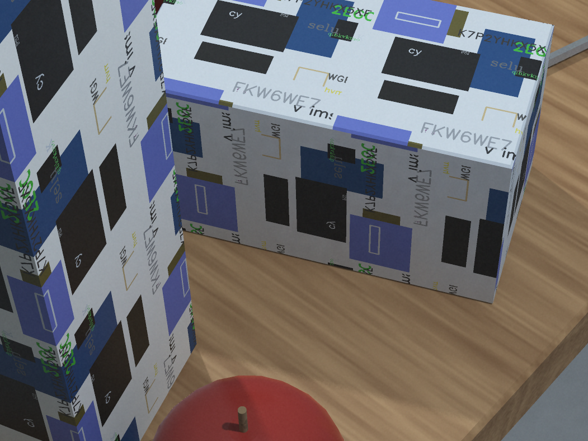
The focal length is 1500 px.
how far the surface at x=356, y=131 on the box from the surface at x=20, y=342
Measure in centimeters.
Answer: approx. 13.2 centimetres
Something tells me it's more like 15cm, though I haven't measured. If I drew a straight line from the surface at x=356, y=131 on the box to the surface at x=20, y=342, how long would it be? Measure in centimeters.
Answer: approx. 13.2 centimetres
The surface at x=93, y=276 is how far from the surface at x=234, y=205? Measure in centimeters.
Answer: approx. 12.1 centimetres
